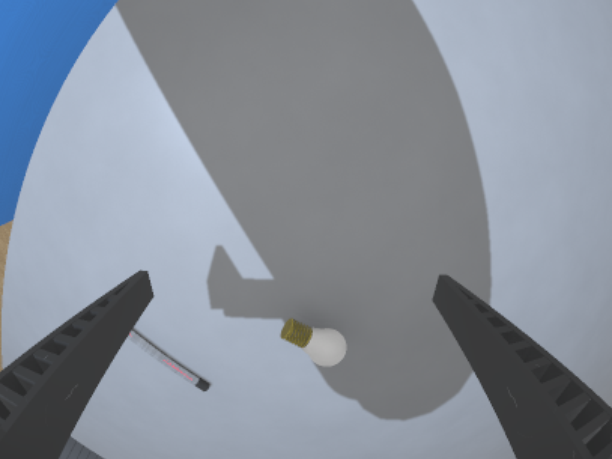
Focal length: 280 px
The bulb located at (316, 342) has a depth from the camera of 0.151 m.
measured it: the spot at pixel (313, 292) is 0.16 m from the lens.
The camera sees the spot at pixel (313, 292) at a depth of 0.16 m.
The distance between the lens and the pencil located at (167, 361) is 0.17 m.
